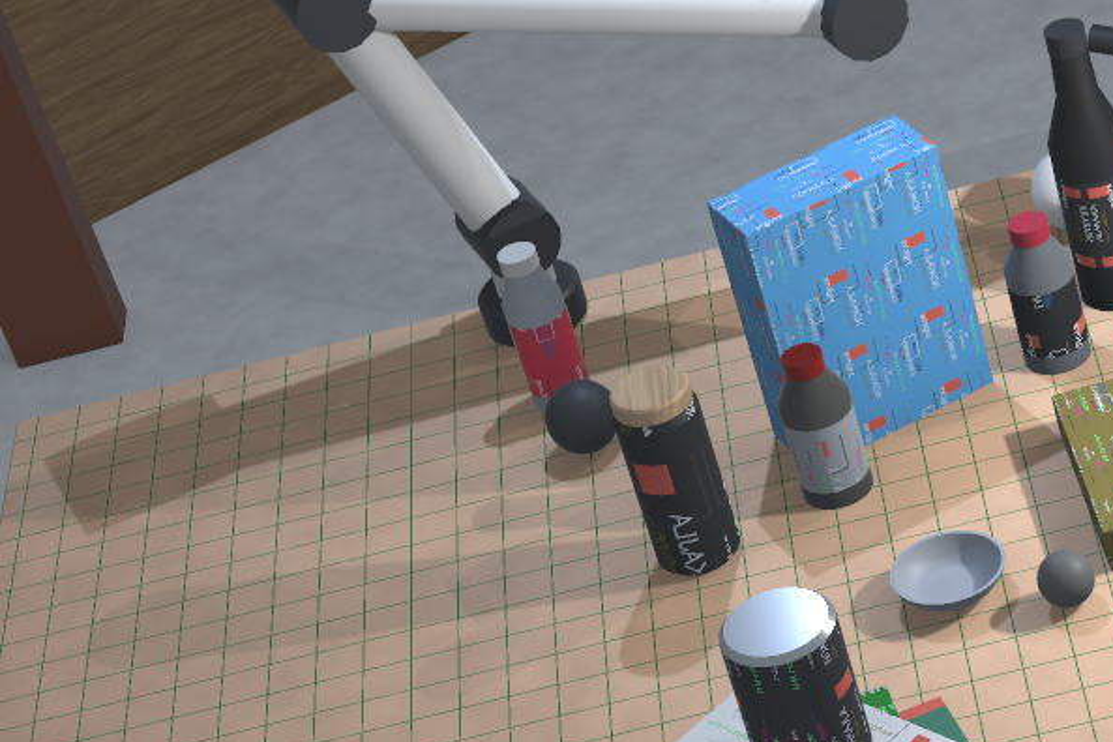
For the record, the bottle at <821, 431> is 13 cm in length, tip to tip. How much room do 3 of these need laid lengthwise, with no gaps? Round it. 39 cm
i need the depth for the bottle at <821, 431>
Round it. 256 cm
